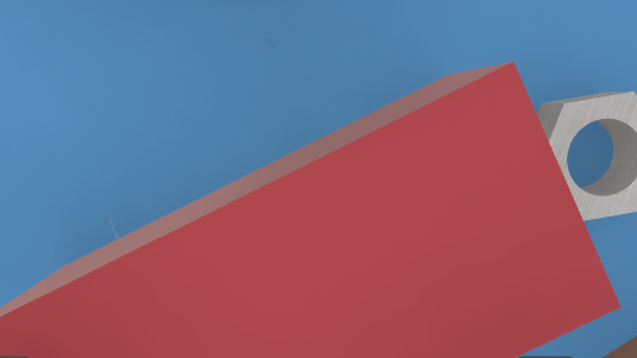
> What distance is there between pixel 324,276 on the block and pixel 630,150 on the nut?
Around 8.1cm.
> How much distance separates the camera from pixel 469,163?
Around 9.7cm.
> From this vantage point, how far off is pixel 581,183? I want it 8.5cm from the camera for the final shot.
Around 14.7cm.
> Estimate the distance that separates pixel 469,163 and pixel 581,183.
Around 6.3cm.
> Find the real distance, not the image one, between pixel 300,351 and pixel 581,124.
Around 7.7cm.
